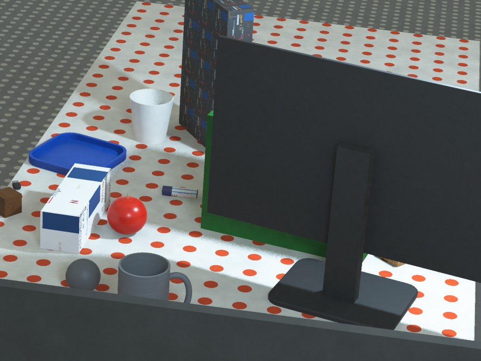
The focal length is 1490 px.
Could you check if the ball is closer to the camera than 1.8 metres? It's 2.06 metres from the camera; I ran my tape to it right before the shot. No
